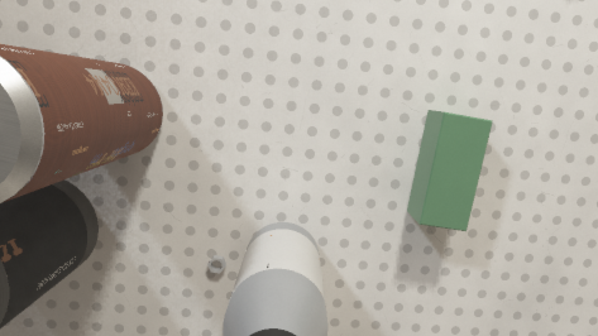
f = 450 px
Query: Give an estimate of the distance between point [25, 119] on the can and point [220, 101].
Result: 0.137 m.
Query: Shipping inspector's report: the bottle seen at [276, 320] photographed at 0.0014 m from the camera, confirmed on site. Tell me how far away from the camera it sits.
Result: I think there's been a mix-up: it looks like 0.177 m, not 0.0014 m.
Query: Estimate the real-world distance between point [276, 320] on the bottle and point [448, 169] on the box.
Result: 0.129 m.
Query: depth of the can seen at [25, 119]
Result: 0.141 m.
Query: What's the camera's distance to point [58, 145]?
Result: 0.155 m.
